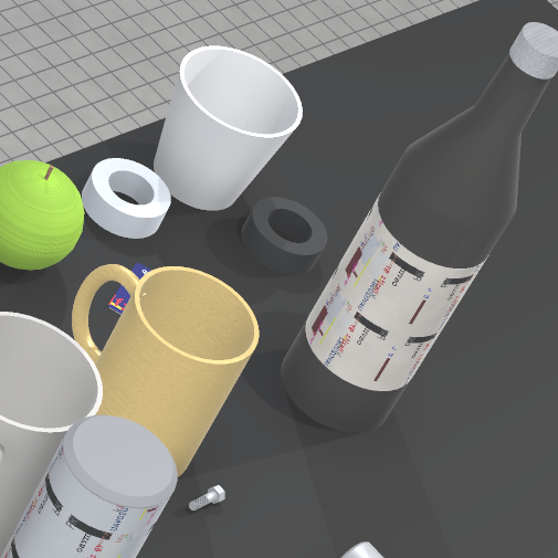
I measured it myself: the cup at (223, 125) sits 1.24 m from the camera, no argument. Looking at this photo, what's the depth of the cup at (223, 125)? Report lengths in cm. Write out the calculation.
Depth = 124.0 cm (given)
There's nothing to calculate: the depth is 124.0 cm.
